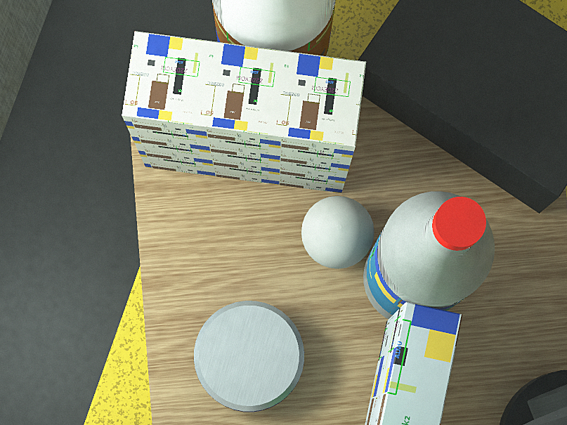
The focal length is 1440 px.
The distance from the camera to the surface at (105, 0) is 1919 mm.
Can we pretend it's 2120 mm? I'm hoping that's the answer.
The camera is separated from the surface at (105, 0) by 1919 mm.
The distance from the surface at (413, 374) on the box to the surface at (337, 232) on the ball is 164 mm.
